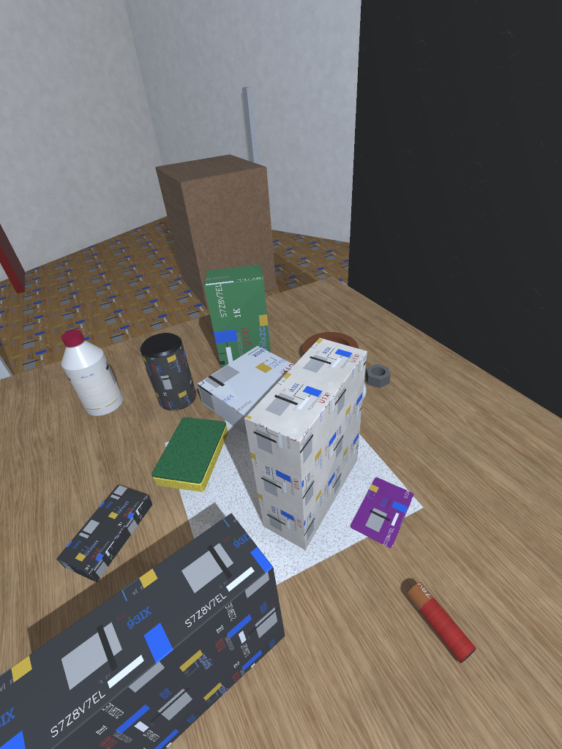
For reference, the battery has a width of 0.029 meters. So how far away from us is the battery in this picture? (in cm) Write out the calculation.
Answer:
Physical size = 2.9 cm (given)
Edges: (432, 628), (449, 615)
Size in pixels = sqrt((449 - 432)**2 + (628 - 615)**2) = 21 px
Focal length ~ 380 px
Depth = focal length * physical size / size in pixels = 380 * 2.9 / 21 = 52.5 cm
